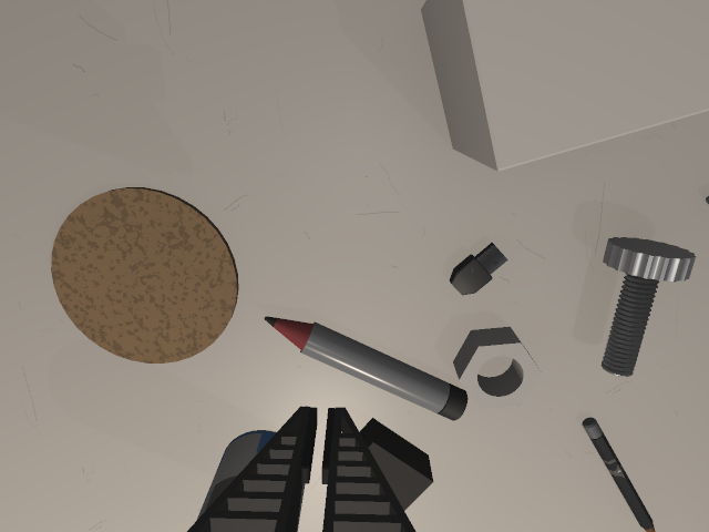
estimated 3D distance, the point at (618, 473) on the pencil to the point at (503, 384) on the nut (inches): 3.9
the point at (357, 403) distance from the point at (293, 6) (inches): 8.5
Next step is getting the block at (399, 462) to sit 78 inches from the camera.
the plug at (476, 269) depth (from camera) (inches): 10.3
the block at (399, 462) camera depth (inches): 11.1
